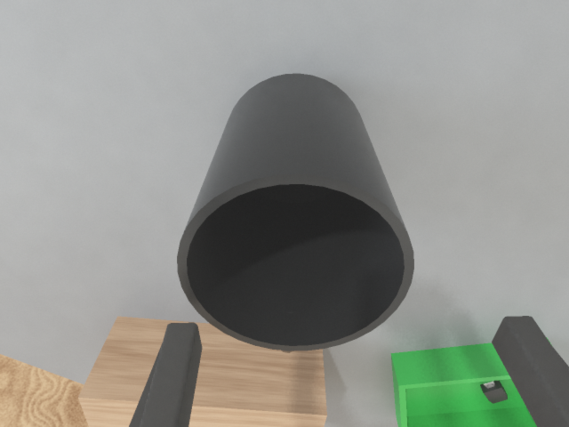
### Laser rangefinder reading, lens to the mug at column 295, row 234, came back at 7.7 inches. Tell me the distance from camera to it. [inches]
7.7 inches.

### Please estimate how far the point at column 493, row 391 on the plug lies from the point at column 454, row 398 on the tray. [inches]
1.3 inches.

